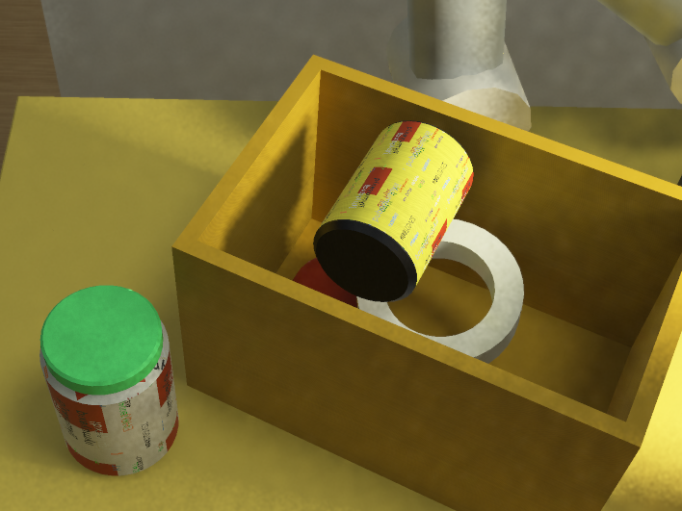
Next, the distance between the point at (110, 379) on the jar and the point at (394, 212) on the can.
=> 20.7 centimeters
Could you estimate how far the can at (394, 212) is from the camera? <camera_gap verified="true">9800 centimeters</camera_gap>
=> It looks closer to 67.6 centimeters, so I'd double-check that 9800 centimeters.
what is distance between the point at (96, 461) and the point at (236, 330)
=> 13.8 centimeters
